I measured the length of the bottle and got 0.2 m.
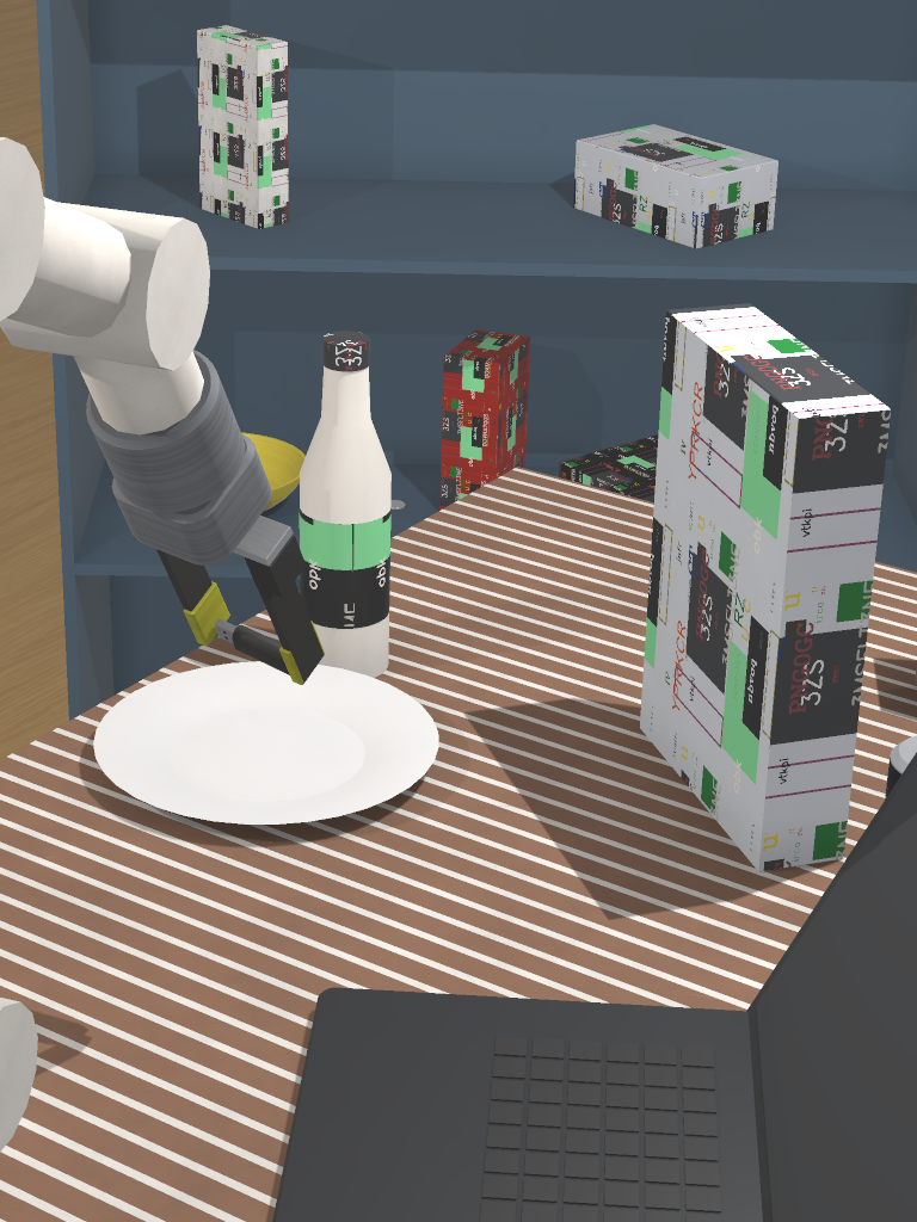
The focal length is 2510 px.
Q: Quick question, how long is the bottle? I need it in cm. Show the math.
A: Physical size = 20.0 cm, as given
No estimate is needed, so the answer is 20.0 cm.
